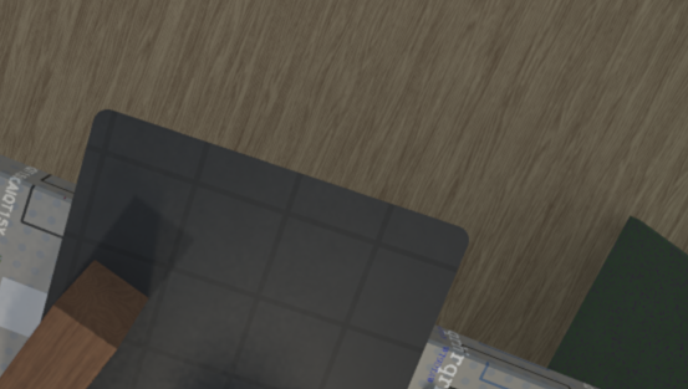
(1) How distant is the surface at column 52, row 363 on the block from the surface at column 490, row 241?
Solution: about 104.5cm
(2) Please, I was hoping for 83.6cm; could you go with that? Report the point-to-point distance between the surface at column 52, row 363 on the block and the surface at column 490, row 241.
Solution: about 104.5cm
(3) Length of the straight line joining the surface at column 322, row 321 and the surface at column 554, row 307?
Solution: about 102.2cm
